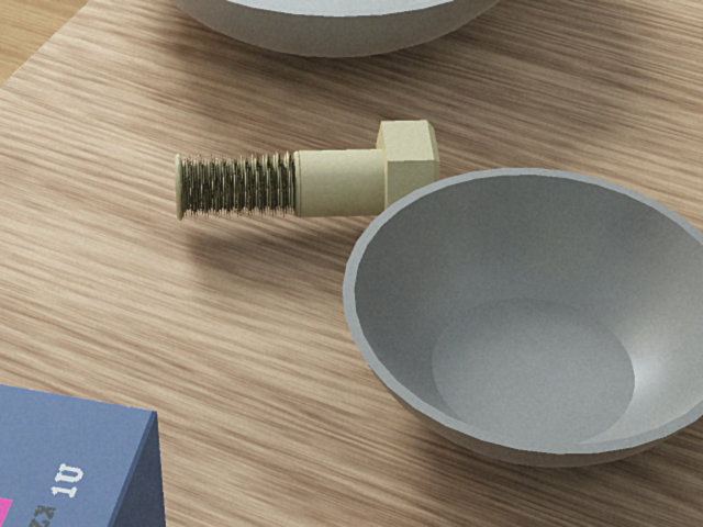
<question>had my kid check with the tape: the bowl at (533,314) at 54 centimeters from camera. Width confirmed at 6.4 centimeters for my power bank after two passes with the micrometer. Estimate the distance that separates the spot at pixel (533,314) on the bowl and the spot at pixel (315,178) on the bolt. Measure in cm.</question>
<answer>9</answer>
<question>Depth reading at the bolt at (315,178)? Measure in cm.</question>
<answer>55.3</answer>
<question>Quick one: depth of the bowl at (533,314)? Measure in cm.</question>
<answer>54</answer>
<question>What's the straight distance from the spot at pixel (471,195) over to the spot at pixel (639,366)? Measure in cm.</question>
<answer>8.2</answer>
